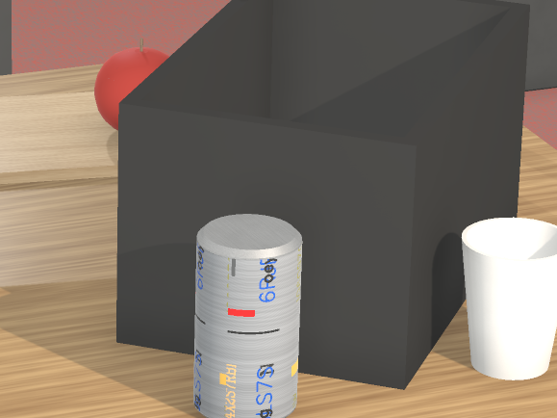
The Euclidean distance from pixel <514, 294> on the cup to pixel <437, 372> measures 0.08 metres.
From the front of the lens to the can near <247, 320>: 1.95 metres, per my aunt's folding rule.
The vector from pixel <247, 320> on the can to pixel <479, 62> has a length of 0.29 metres.
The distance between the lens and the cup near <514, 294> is 2.03 metres.
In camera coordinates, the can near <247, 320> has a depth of 1.95 metres.
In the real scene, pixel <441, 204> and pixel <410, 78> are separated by 0.23 metres, point to point.
